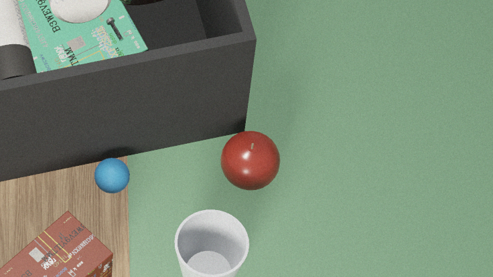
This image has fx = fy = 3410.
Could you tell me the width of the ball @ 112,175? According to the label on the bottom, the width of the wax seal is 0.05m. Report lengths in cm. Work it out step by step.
Distance from the camera ≈ 380.0 cm
Endpoints: (94, 175), (129, 175)
Size in pixels = 129 − 94 = 35 px
Actual size = distance from the camera × size in pixels ÷ focal length = 380.0 × 35 ÷ 3410 = 3.9 cm
